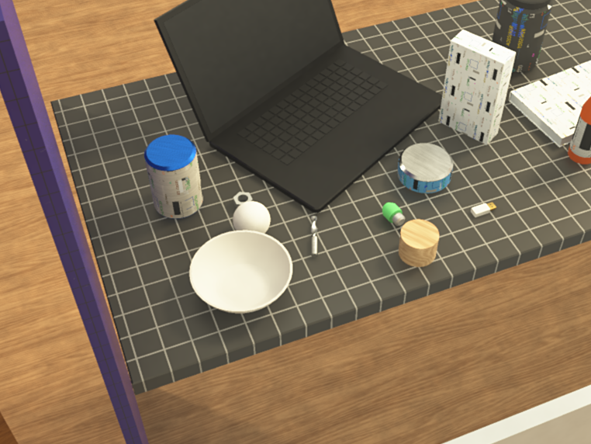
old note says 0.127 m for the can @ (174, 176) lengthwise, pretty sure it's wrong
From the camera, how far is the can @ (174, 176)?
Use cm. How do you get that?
Actual size ≈ 12.5 cm
Edges: (167, 135), (179, 218)
Size in the image = √((179 − 167)² + (218 − 135)²) = 84 px
Focal length ≈ 830 px
Depth = focal length × actual size ÷ size in the image = 830 × 12.5 ÷ 84 = 123.5 cm
